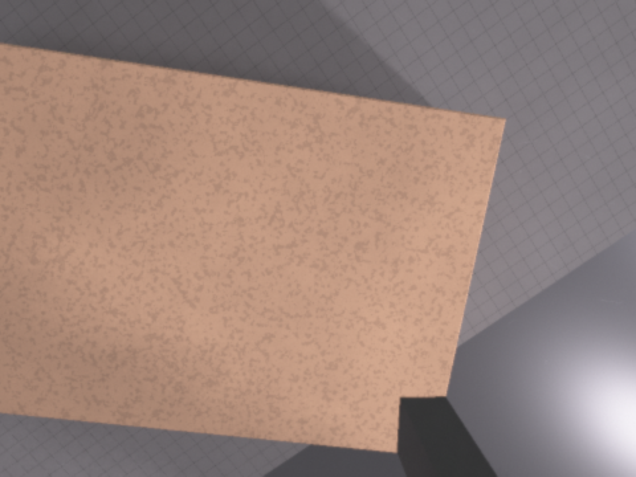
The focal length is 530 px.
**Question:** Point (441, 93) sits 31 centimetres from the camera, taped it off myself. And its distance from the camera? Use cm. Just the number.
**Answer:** 31

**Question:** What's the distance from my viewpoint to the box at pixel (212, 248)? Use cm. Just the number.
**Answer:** 23.8

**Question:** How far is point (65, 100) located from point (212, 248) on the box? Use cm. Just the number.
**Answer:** 8.8

